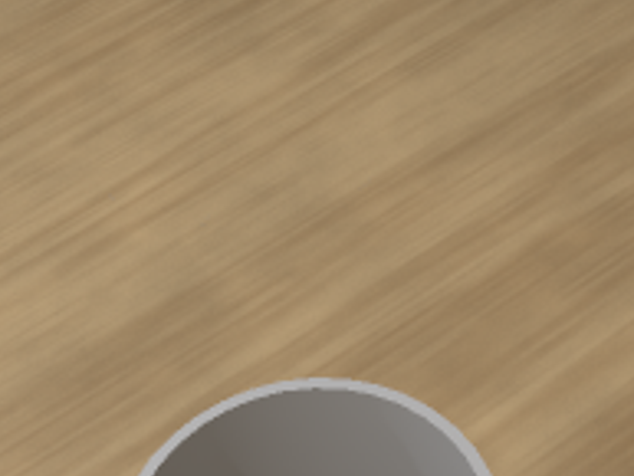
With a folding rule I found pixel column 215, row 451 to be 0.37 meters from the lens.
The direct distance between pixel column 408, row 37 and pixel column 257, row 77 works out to 0.07 meters.
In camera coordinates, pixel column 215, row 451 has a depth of 0.37 meters.
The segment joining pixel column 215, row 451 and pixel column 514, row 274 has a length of 0.2 meters.
